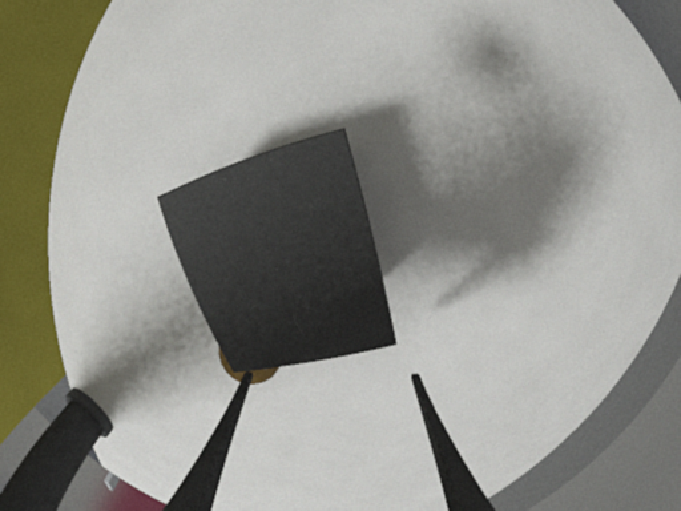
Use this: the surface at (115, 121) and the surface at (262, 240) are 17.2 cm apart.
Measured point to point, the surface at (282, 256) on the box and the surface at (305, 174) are 3 cm apart.
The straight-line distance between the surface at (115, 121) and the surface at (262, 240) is 17.2 cm.
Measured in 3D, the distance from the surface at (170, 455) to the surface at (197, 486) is 33.6 cm.
